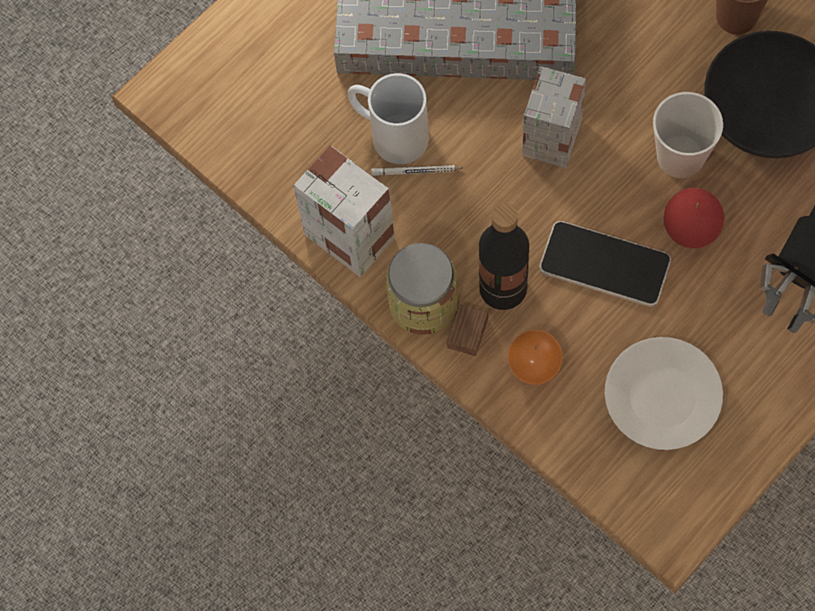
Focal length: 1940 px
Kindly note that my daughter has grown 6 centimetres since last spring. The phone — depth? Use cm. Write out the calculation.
Real size ~ 15.3 cm
Edge pixels: (547, 245), (664, 281)
Apparent size = sqrt((664 - 547)**2 + (281 - 245)**2) = 122 px
Depth = focal length * real size / apparent size = 1940 * 15.3 / 122 = 243.3 cm
